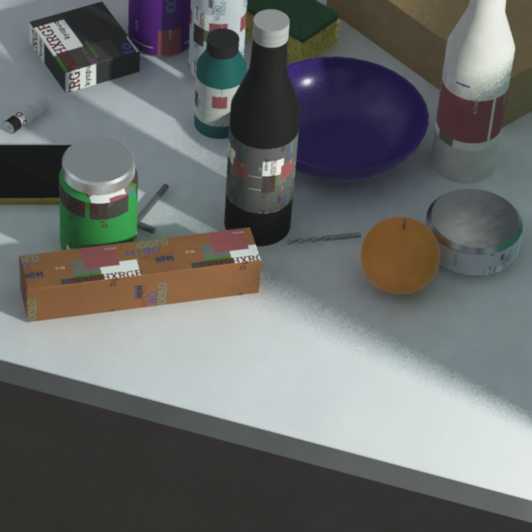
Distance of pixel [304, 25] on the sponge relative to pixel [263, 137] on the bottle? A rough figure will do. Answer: 0.3 m.
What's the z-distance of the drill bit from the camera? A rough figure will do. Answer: 2 m.
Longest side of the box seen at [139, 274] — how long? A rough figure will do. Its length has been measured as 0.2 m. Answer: 0.2 m.
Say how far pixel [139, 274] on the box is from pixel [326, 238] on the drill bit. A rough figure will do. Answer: 0.2 m.
